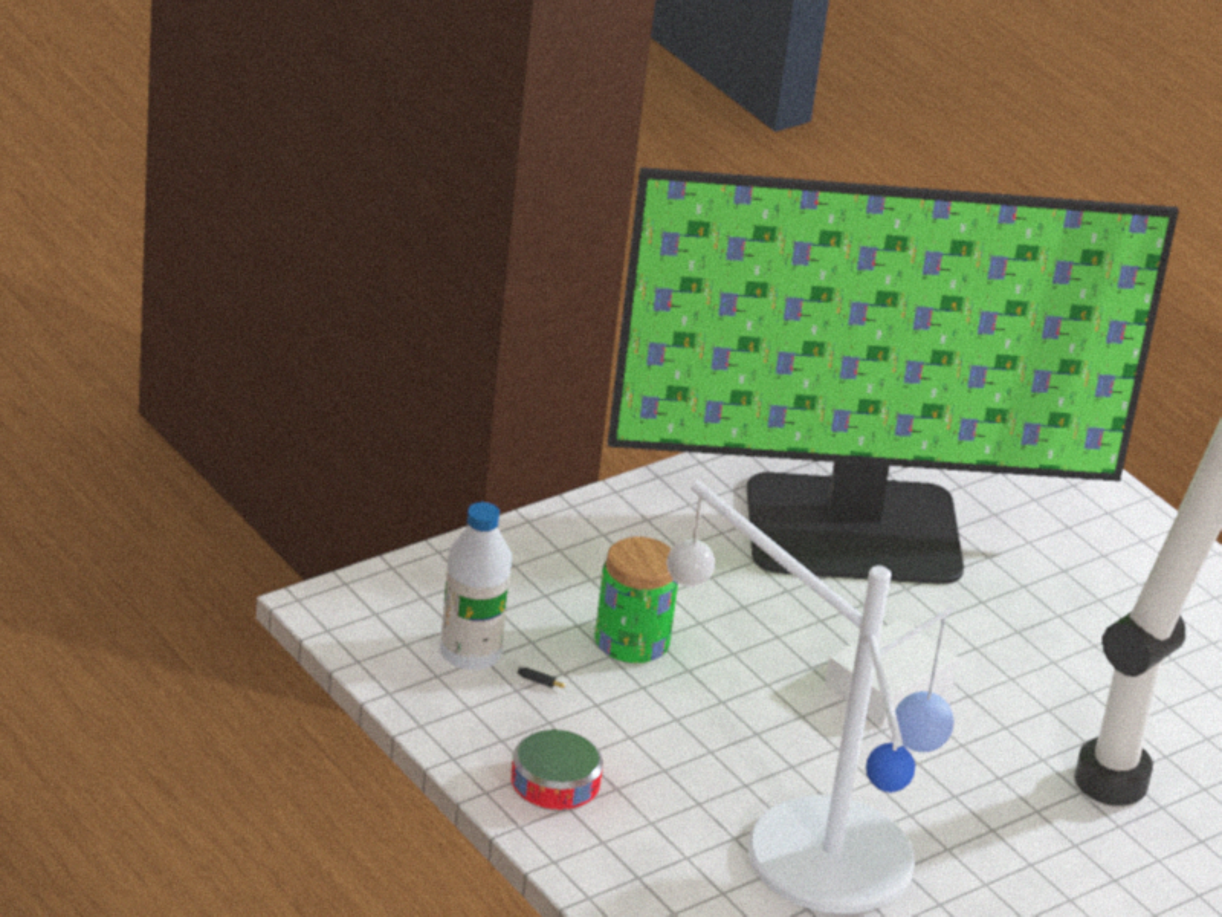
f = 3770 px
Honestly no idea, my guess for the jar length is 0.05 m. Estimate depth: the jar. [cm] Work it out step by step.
Actual size ≈ 12.5 cm
Opposite edges: (629, 663), (645, 537)
Size in pixels = √((645 − 629)² + (663 − 537)²) = 127 px
Depth = focal length × actual size / size in pixels = 3770 × 12.5 / 127 = 371.1 cm
